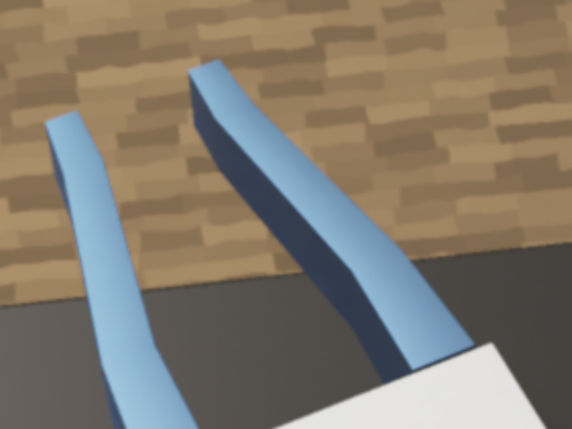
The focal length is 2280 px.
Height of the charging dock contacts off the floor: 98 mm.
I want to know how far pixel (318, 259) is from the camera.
601 mm.

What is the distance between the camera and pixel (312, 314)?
827 mm.

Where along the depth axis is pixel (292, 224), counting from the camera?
606 mm.

